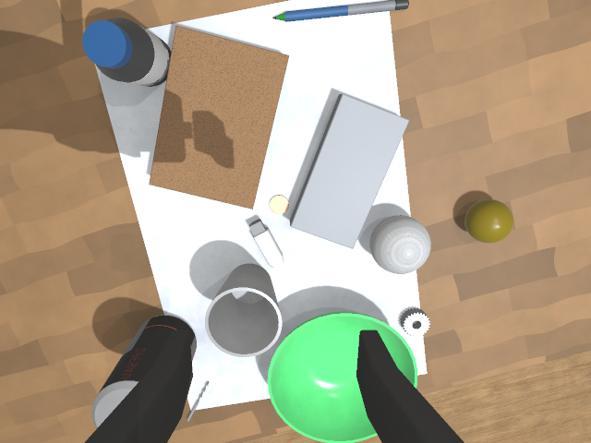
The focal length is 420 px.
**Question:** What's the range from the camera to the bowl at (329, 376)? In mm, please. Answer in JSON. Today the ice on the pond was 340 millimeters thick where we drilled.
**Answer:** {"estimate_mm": 473}

